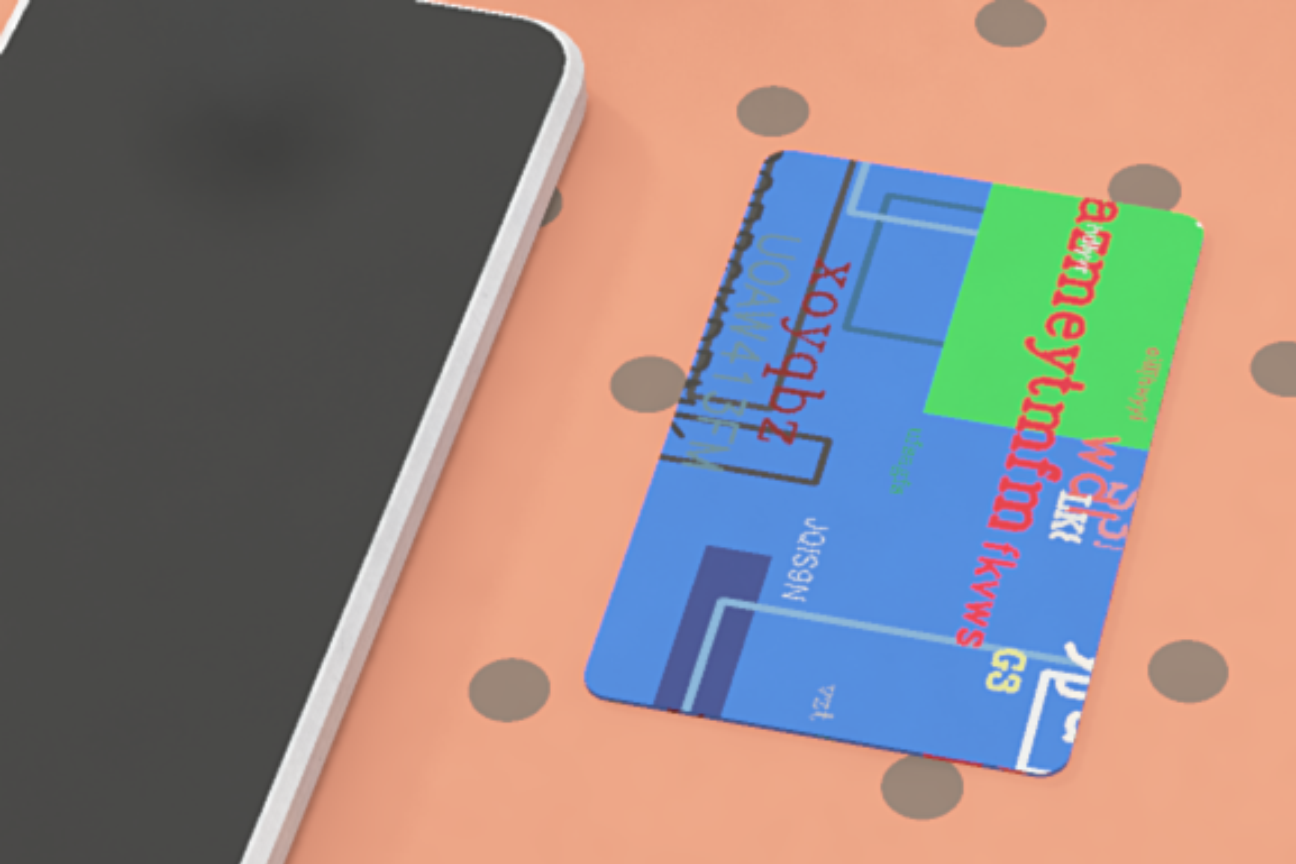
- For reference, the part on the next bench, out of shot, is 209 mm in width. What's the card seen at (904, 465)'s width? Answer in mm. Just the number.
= 54
